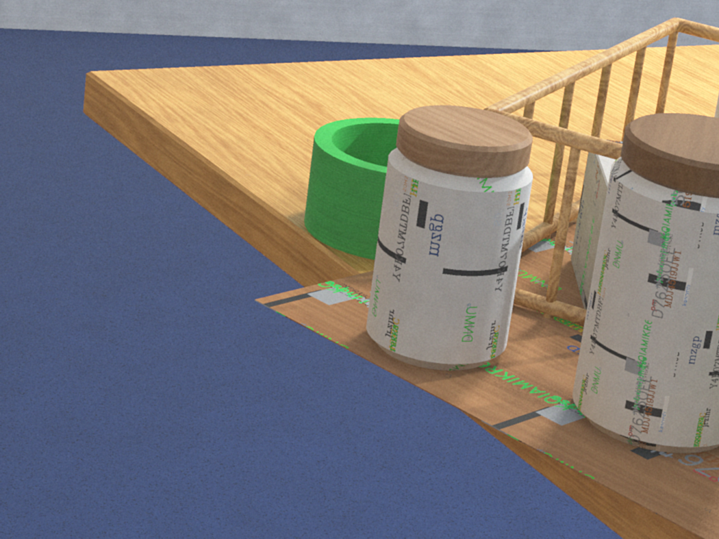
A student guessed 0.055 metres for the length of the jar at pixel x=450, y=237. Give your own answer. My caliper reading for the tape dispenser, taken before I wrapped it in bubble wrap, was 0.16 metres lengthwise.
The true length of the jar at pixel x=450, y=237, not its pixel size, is 0.122 metres.
